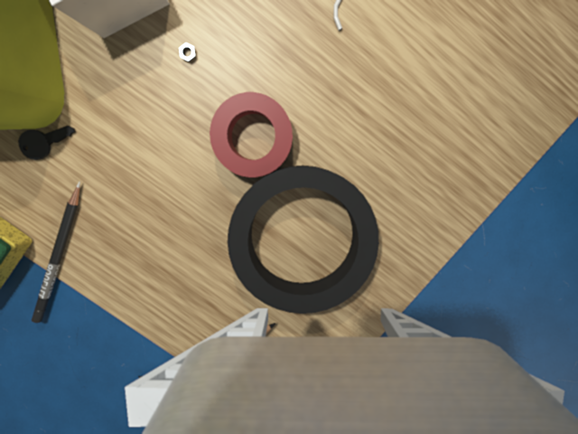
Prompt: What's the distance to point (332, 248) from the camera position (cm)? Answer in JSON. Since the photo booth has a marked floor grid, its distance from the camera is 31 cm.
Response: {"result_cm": 31}

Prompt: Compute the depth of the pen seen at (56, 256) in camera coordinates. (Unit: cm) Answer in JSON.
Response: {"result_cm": 30.4}

